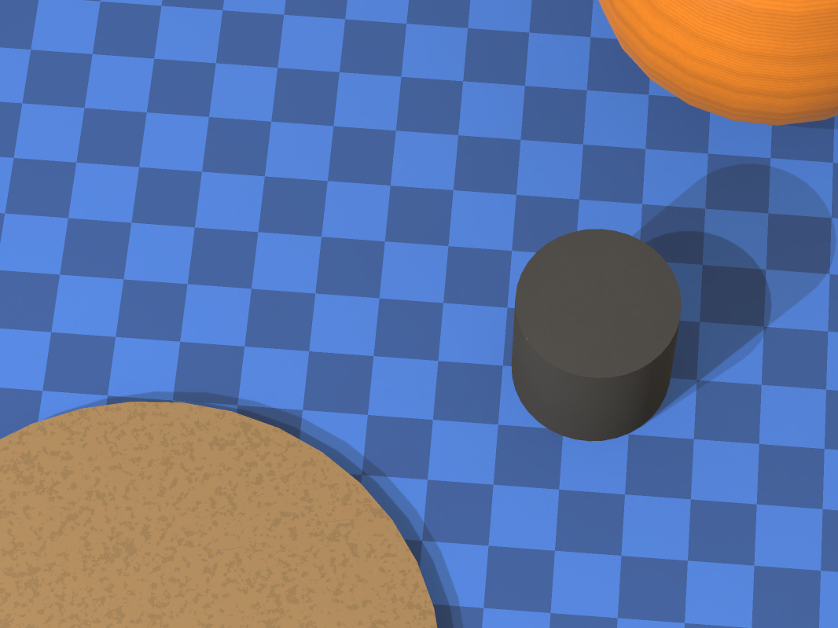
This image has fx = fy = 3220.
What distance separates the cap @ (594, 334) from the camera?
Approximately 20.9 inches.
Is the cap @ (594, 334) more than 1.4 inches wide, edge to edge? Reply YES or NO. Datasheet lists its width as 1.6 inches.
YES
